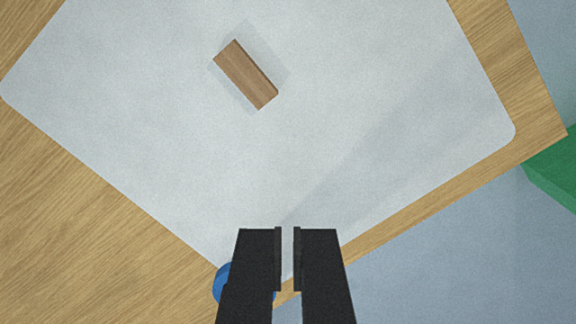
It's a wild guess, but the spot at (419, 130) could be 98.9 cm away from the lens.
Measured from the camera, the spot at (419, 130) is 36.7 cm away.
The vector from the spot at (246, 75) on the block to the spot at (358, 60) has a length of 11.5 cm.
